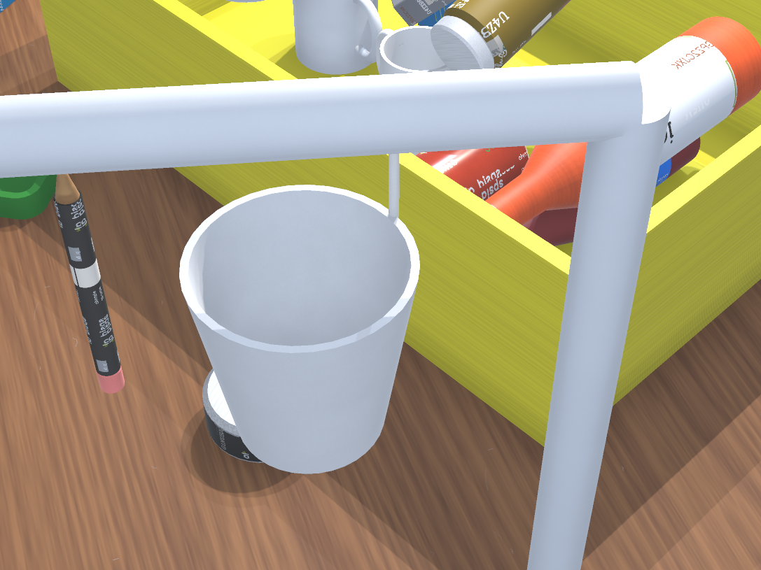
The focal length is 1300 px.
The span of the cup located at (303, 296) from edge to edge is 7.5 centimetres.
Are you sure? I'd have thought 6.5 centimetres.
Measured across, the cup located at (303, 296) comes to 7.5 centimetres.
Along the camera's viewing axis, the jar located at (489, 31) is 100.4 centimetres out.
